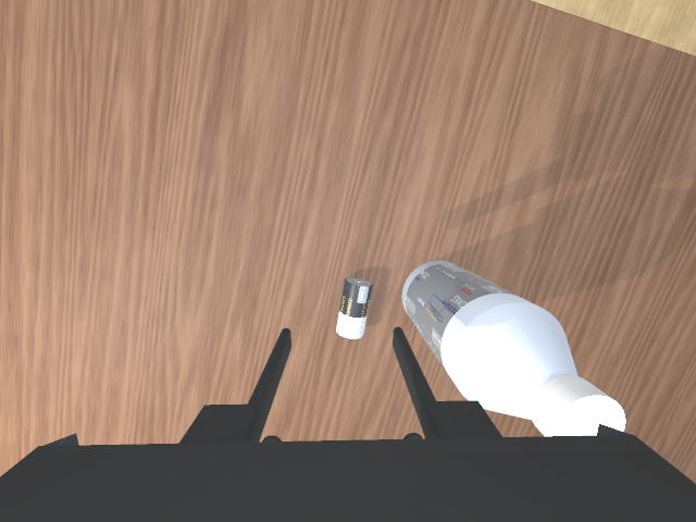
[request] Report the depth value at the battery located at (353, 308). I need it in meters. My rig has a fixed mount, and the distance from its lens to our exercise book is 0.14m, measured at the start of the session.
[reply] 0.254m
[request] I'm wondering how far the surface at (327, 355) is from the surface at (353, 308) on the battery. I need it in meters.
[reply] 0.068m
